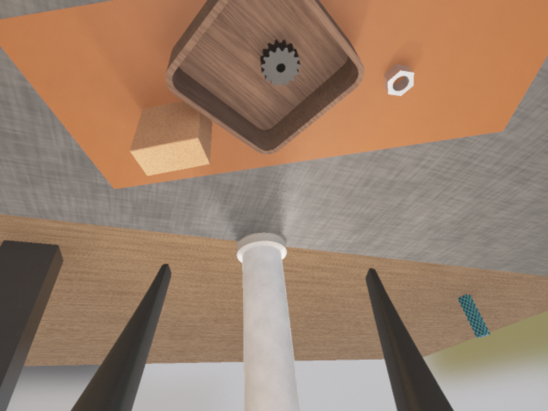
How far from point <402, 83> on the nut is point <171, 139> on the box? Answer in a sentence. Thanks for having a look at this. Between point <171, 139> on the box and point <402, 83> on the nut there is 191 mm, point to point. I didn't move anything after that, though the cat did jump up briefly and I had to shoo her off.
It comes to 191 mm.

